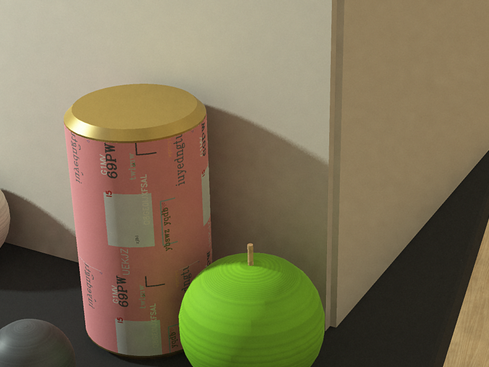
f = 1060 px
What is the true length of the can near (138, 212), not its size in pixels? It's about 5.2 inches long.
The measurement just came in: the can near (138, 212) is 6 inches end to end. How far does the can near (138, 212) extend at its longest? According to the information above, 6 inches.
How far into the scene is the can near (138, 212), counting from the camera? It's 21.5 inches away.
